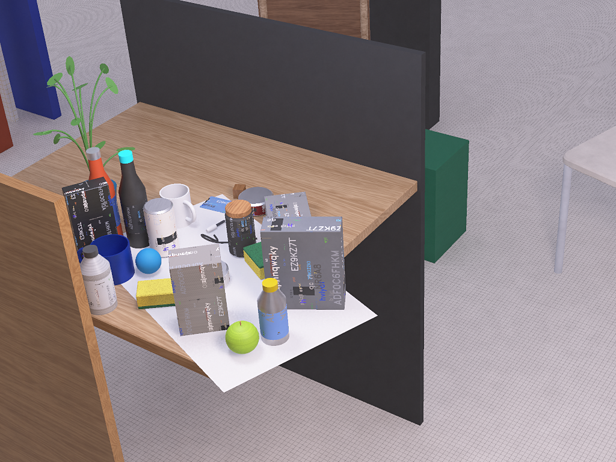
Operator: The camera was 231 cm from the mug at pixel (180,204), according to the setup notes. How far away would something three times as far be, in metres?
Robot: 6.93
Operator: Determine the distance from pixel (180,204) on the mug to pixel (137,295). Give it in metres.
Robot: 0.31
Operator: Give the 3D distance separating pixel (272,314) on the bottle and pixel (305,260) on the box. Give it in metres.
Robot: 0.14
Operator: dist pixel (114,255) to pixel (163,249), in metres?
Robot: 0.13
